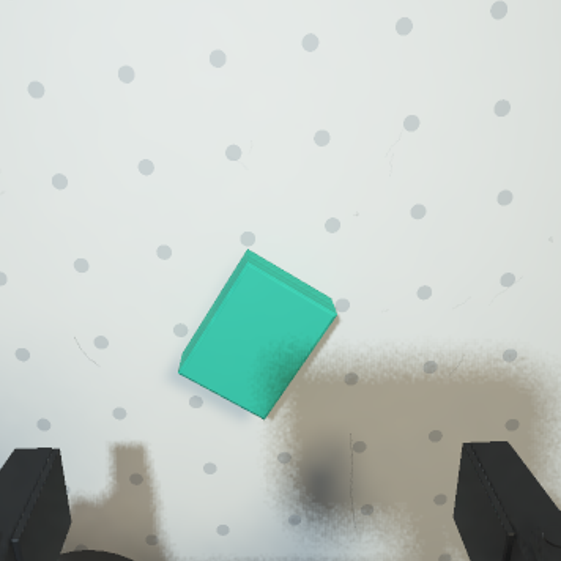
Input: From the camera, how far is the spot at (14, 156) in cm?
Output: 19.2
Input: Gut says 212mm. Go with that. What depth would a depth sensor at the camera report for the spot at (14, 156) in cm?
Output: 19.2
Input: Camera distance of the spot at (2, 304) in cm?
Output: 20.5
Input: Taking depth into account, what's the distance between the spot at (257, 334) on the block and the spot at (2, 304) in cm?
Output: 8.1
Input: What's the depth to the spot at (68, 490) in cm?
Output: 22.6
